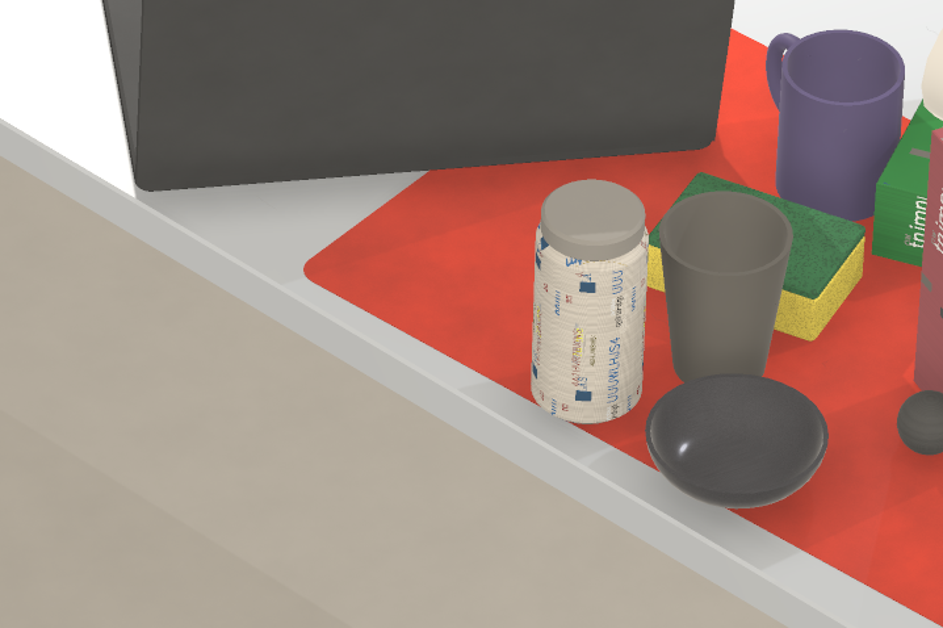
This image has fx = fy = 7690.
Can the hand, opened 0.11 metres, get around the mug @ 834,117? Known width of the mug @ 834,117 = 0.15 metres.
No.

